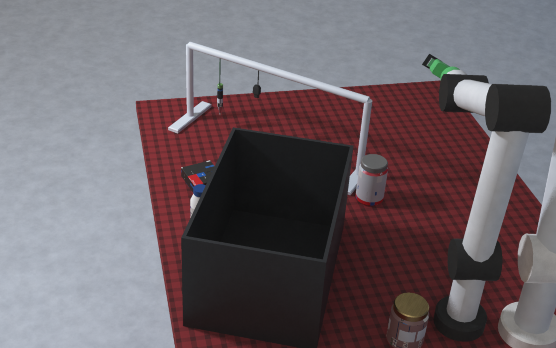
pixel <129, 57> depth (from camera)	433 cm
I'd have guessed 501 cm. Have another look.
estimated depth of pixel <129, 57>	433 cm
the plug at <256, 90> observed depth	205 cm
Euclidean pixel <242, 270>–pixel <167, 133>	75 cm
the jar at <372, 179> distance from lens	189 cm
